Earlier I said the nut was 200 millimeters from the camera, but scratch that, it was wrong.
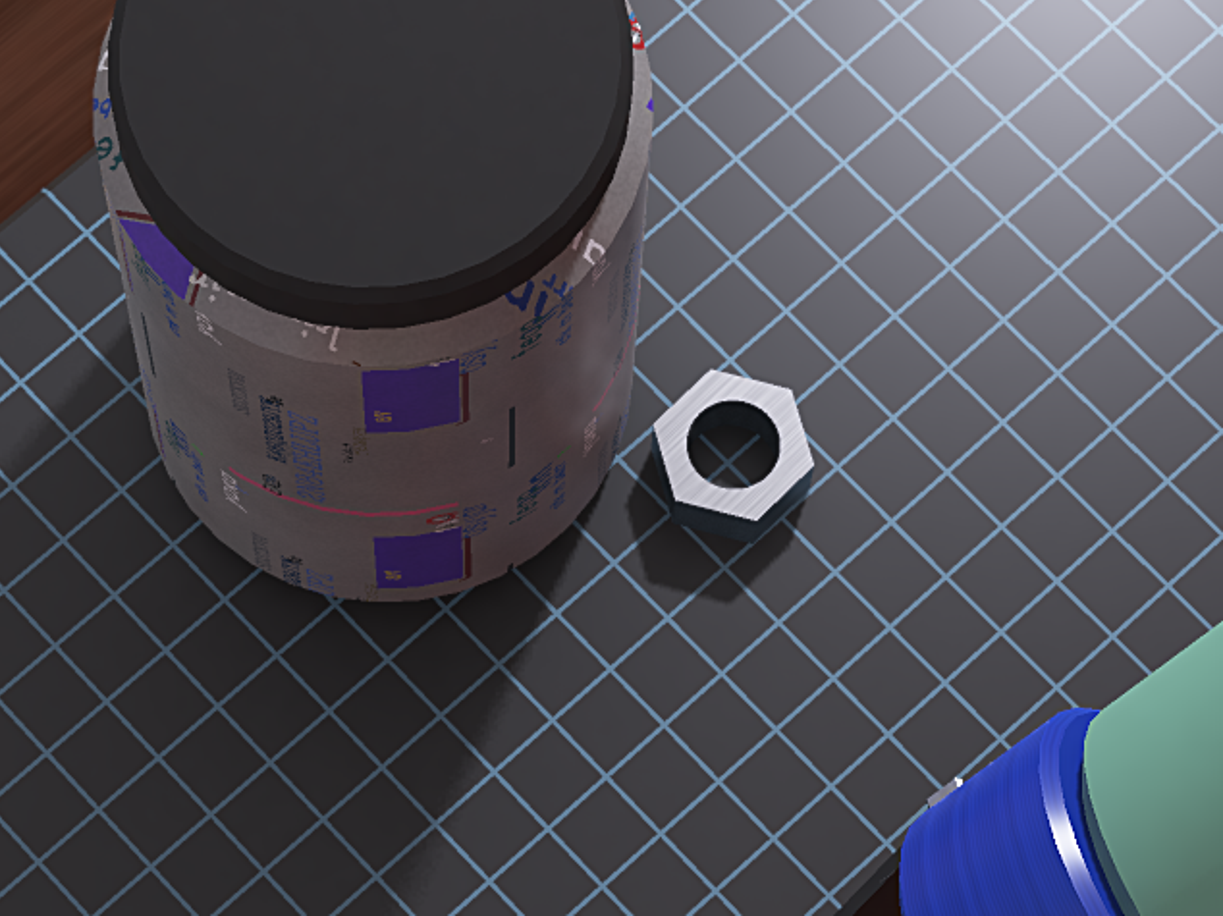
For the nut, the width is 29 millimeters.
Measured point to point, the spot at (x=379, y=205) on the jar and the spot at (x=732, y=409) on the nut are 153 millimeters apart.
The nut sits 891 millimeters from the camera.
